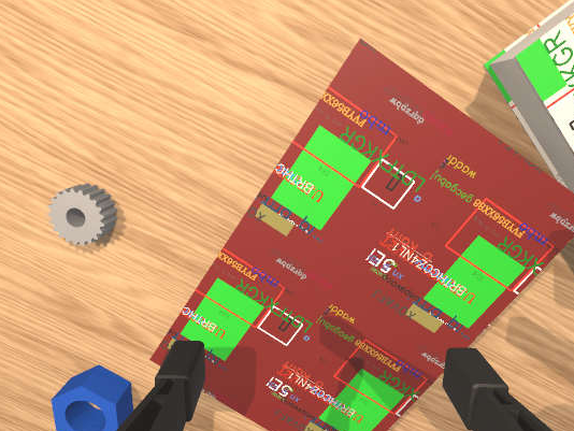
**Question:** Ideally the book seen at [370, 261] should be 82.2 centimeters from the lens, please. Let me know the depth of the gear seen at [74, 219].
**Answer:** Approx. 20.9 centimeters.

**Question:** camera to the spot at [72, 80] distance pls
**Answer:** Approx. 20.1 centimeters.

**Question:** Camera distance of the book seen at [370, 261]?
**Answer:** Approx. 18.3 centimeters.

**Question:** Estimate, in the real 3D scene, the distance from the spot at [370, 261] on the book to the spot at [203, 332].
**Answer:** Approx. 8.9 centimeters.

